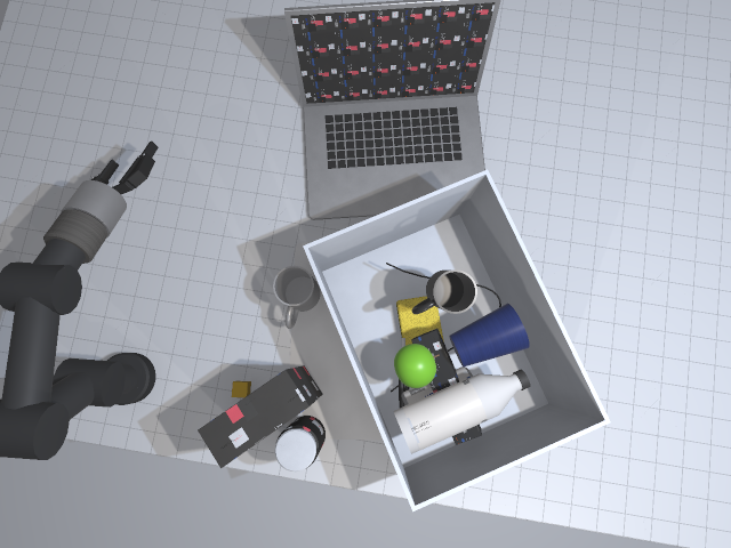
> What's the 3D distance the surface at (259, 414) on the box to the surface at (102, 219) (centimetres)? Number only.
39
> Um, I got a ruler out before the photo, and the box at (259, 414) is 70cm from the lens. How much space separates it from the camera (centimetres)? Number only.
70
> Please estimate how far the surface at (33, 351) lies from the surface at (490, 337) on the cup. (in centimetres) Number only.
64
